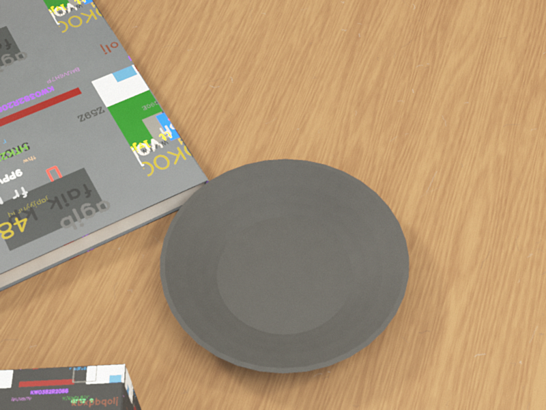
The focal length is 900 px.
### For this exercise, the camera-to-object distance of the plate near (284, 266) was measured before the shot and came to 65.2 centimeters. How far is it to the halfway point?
32.6 centimeters.

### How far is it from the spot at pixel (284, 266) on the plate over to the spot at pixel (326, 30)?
24.5 centimeters.

